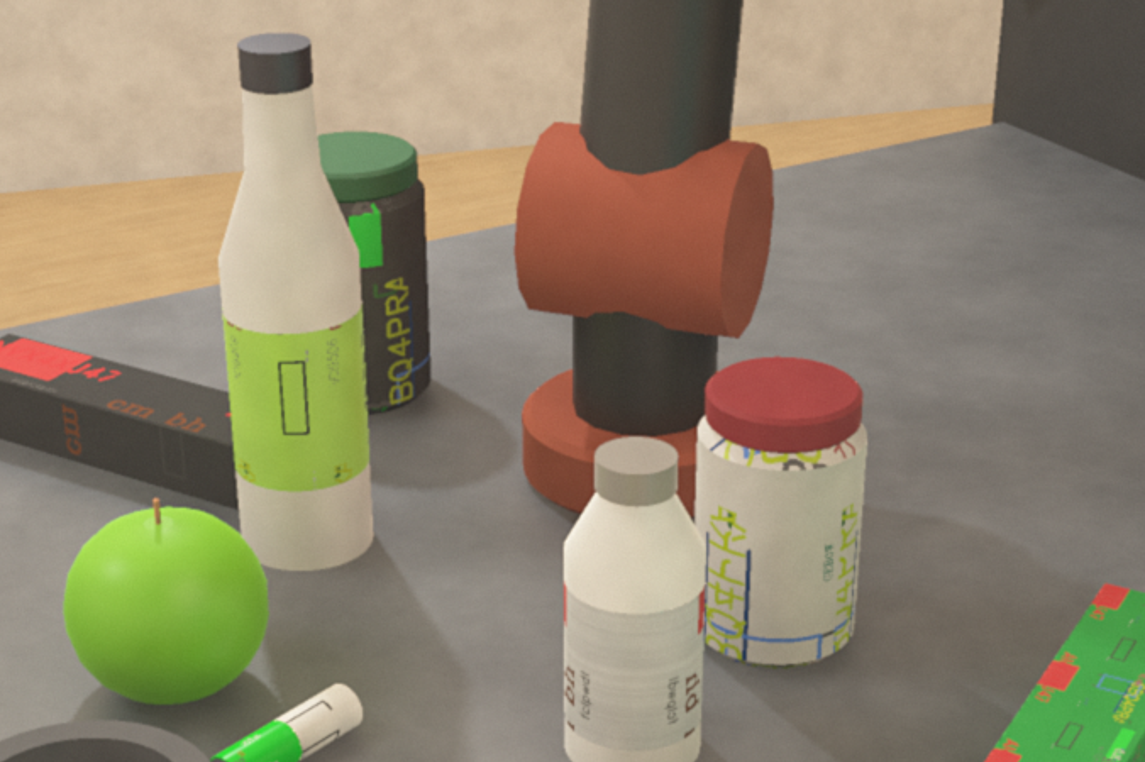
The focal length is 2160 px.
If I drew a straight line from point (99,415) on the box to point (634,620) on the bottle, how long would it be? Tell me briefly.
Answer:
It comes to 36.2 centimeters.
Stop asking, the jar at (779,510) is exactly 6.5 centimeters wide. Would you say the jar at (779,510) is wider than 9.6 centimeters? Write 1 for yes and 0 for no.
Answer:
0
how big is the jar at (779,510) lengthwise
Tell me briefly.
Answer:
12.5 centimeters.
